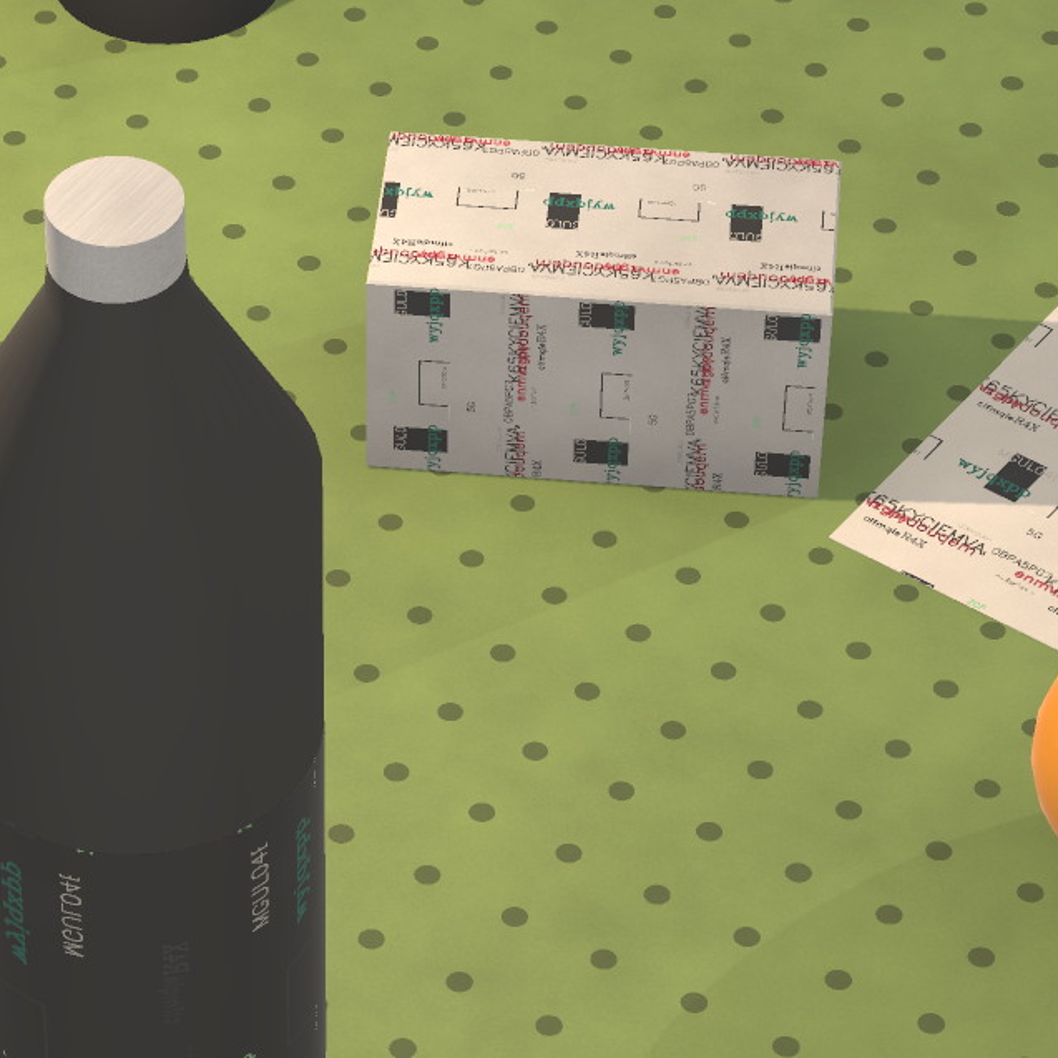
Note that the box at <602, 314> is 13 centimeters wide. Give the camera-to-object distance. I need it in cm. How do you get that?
Physical size = 13.0 cm (as stated)
Endpoints: (368, 296), (831, 329)
Size in the image = sqrt((831 - 368)^2 + (329 - 296)^2) = 464 px
Focal length ≈ 5240 px
Depth = focal length * physical size / size in the image = 5240 * 13.0 / 464 = 146.8 cm
